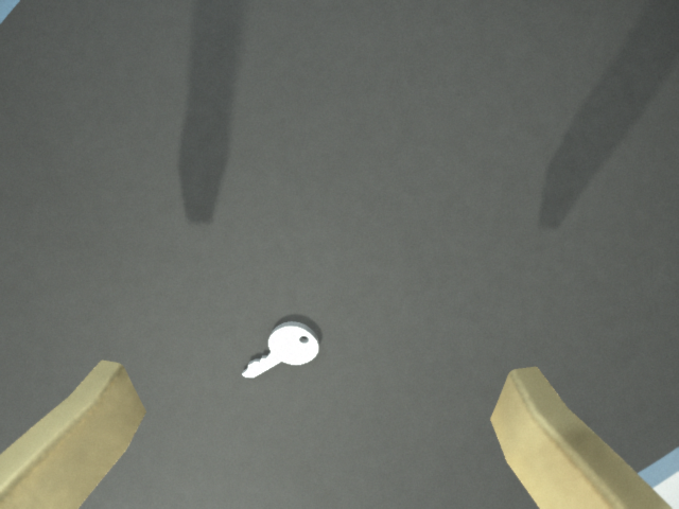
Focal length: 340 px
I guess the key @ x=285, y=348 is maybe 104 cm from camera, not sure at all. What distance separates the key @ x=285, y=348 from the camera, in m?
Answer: 0.129
